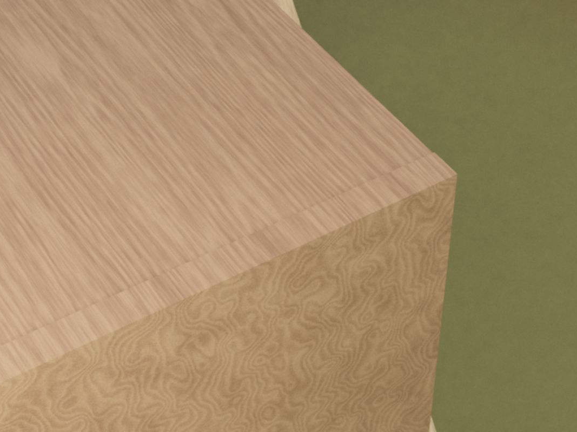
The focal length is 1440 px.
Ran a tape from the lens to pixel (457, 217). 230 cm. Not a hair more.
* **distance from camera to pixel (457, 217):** 230 cm
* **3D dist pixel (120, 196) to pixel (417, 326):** 15 cm
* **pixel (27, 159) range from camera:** 59 cm
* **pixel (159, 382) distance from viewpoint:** 55 cm
